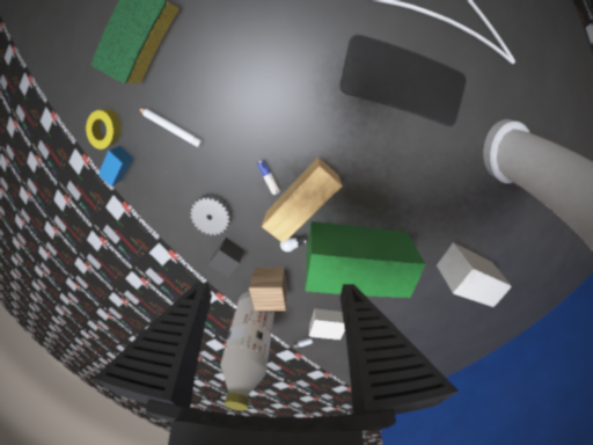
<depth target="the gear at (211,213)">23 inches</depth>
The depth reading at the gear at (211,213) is 23 inches.
